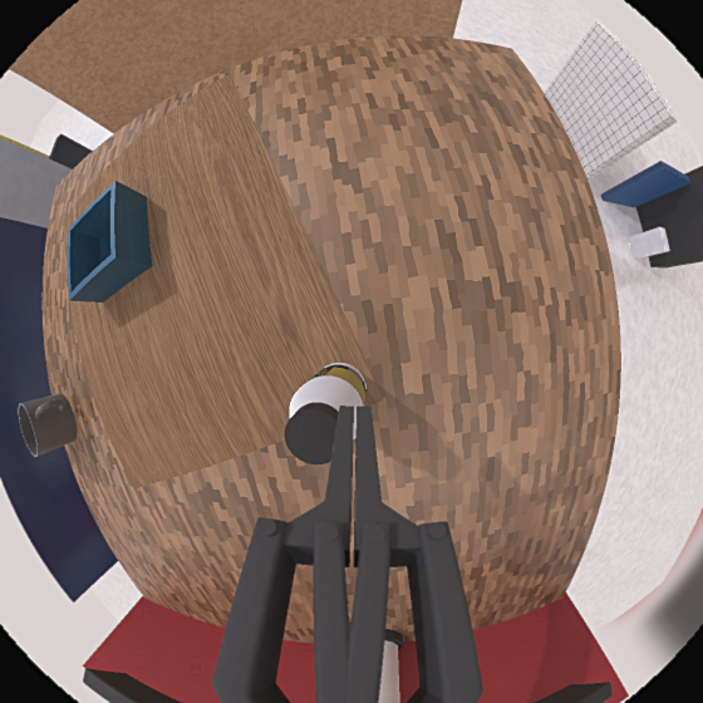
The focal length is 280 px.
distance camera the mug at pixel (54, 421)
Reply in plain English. Relative to the camera, the mug at pixel (54, 421) sits at a depth of 241mm.
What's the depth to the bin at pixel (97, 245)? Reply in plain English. Seen from the camera, the bin at pixel (97, 245) lies at a depth of 247mm.
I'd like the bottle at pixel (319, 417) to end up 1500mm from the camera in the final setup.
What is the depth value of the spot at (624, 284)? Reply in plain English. The camera sees the spot at (624, 284) at a depth of 963mm.
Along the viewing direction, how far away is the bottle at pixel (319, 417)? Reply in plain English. Relative to the camera, the bottle at pixel (319, 417) sits at a depth of 129mm.
